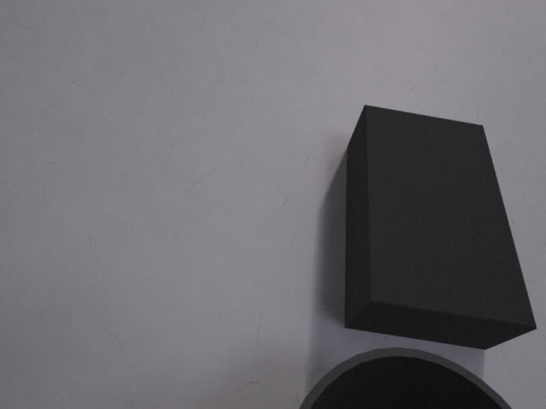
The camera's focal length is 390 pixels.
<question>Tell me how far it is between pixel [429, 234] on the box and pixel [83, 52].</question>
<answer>31.4 centimeters.</answer>
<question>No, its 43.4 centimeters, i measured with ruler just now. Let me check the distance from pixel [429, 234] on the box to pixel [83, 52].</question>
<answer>43.4 centimeters.</answer>
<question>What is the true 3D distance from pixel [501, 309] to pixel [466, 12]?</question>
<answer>54.2 centimeters.</answer>
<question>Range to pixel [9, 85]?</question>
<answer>41.7 centimeters.</answer>
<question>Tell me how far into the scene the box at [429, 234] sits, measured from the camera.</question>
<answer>29.7 centimeters.</answer>
